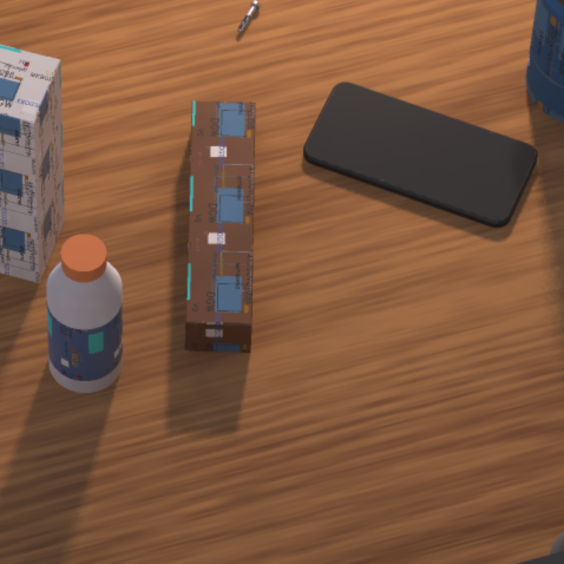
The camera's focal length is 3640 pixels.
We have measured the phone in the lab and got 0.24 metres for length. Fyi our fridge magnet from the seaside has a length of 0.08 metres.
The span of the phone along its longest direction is 0.24 metres.
